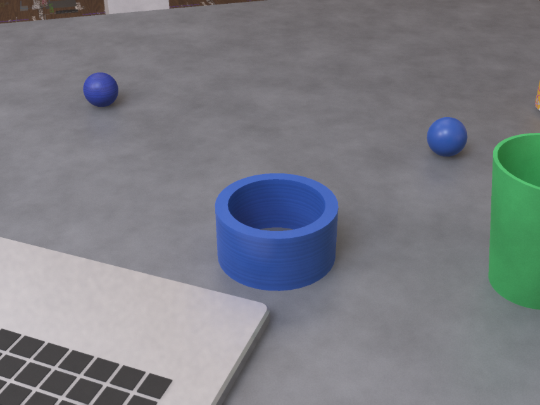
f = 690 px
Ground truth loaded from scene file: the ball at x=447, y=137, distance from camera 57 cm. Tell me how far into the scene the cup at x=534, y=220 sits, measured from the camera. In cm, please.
38.6 cm
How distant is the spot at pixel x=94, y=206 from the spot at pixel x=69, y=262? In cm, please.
8.4 cm
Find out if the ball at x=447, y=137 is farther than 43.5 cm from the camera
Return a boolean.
True
